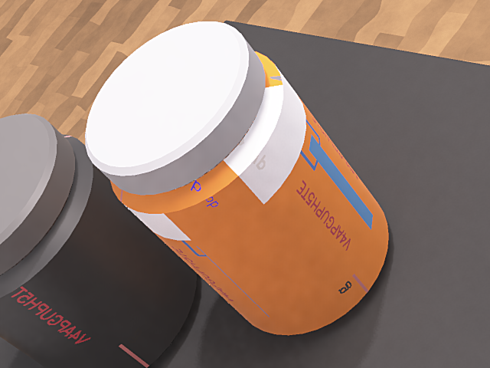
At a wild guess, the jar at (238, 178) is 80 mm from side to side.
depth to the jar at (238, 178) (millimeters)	302
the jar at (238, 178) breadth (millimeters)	68
